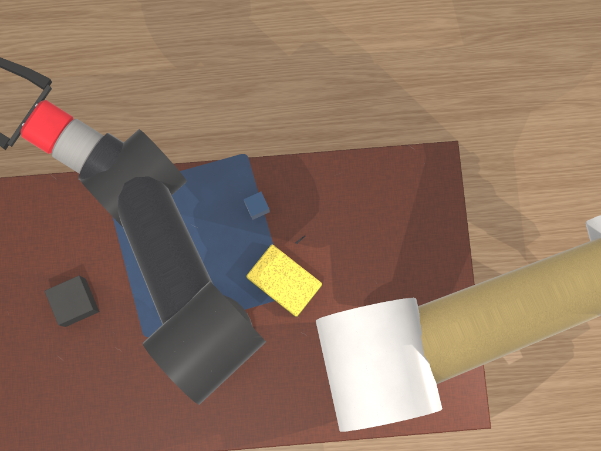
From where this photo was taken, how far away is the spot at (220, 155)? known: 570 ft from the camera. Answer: I think there's been a mix-up: it looks like 7.6 ft, not 570 ft.
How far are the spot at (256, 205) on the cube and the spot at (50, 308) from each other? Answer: 1.3 ft.
